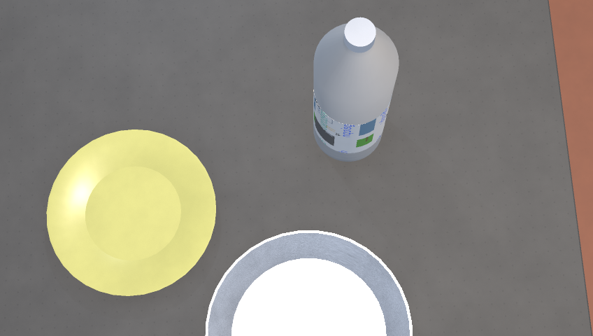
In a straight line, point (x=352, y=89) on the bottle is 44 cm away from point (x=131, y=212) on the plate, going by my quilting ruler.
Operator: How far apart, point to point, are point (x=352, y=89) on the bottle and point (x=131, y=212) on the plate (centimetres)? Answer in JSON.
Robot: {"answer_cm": 44}
